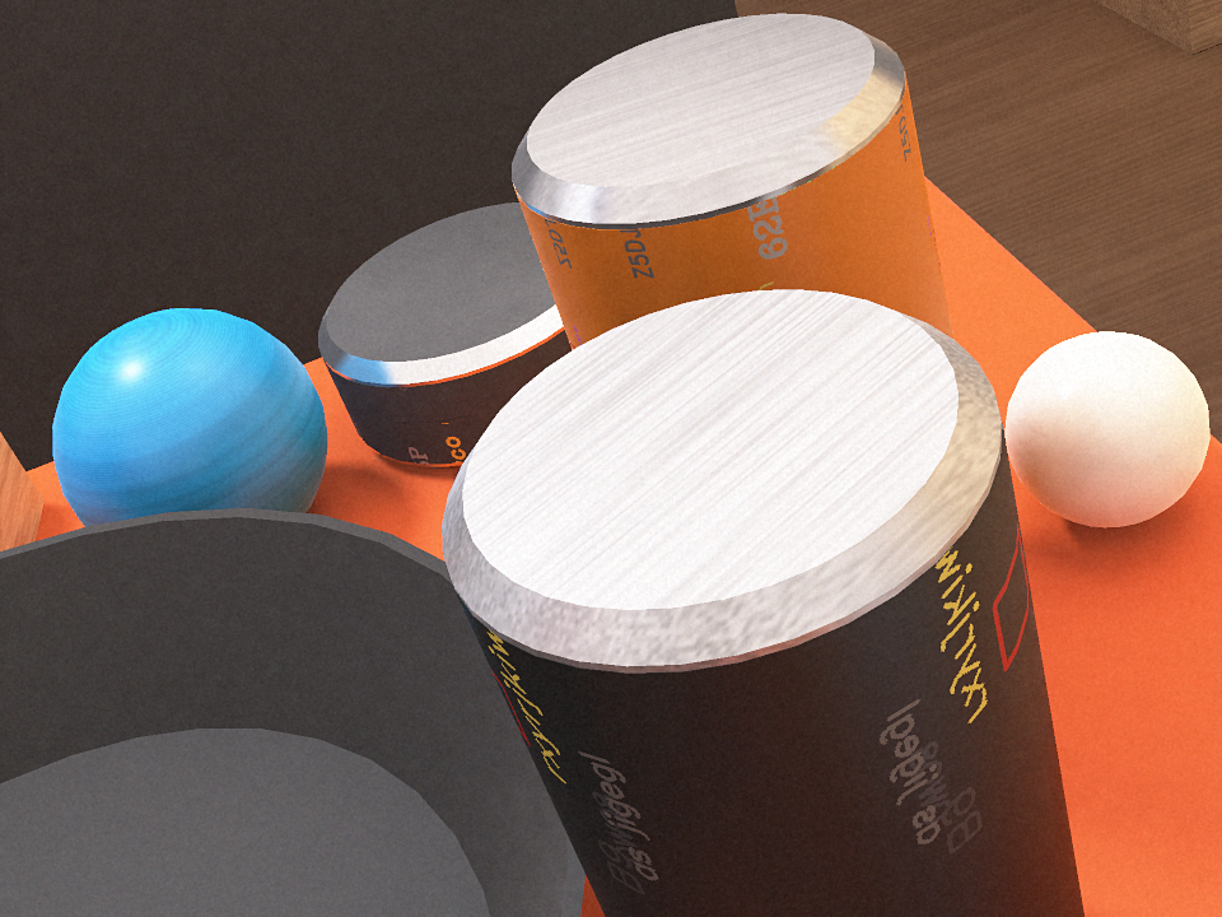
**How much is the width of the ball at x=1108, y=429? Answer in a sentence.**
The width across the ball at x=1108, y=429 works out to 39 millimetres.

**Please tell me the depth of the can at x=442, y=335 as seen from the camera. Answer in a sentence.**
The distance from the camera to the can at x=442, y=335 is 393 millimetres.

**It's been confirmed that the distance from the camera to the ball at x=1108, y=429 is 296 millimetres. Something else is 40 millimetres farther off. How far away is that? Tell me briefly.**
That comes to 336 millimetres.

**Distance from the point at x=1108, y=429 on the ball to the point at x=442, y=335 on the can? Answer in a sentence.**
As the crow flies, the point at x=442, y=335 on the can to the point at x=1108, y=429 on the ball is 170 millimetres.

